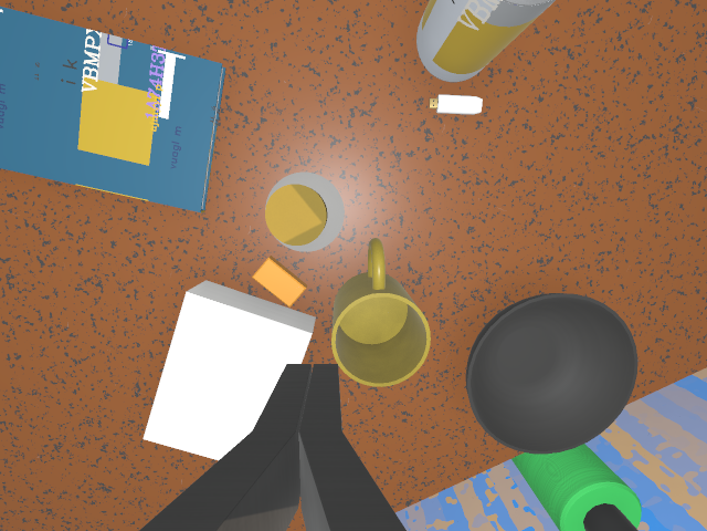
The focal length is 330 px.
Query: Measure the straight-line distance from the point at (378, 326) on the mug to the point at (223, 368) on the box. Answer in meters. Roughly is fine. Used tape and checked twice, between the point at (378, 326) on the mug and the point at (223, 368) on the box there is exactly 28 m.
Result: It looks closer to 0.14 m, so I'd double-check that 28 m.
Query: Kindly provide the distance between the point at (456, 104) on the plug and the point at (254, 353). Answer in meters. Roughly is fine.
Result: 0.27 m.
